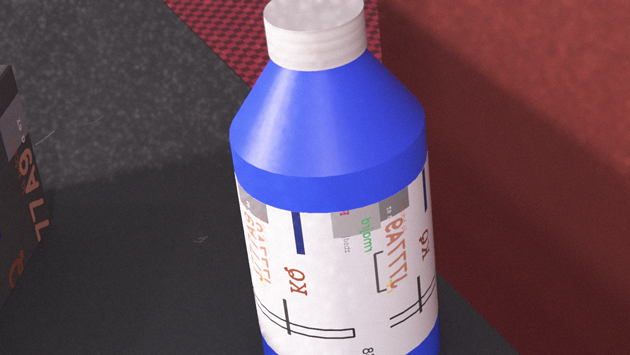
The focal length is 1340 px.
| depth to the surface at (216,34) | 2774mm |
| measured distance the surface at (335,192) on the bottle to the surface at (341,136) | 17mm |
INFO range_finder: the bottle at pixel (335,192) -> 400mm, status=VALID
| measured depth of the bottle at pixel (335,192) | 400mm |
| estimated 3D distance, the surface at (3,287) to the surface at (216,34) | 2303mm |
